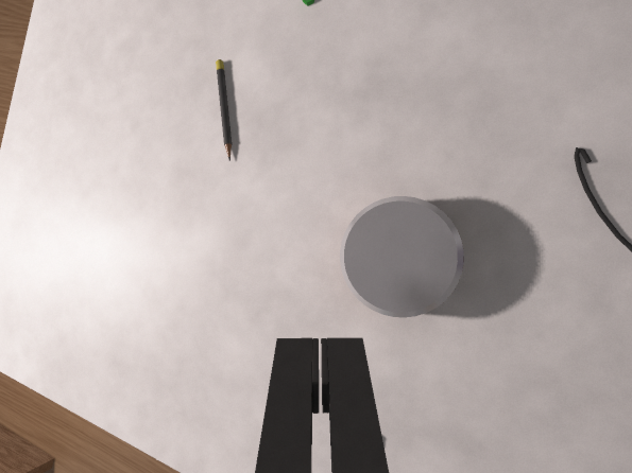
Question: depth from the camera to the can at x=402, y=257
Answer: 27.7cm

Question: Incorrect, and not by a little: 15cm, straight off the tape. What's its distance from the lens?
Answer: 15cm

